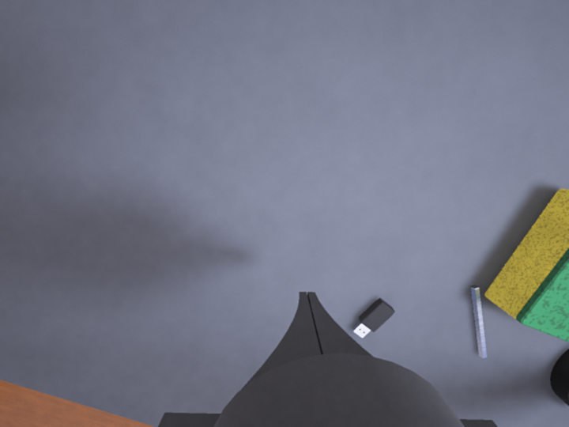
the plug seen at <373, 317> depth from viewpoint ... 23 cm.
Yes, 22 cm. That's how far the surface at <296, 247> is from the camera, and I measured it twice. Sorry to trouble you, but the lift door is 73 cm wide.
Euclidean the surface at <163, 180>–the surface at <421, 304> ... 26 cm.
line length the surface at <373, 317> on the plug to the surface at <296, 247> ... 10 cm.
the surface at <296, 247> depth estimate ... 22 cm.
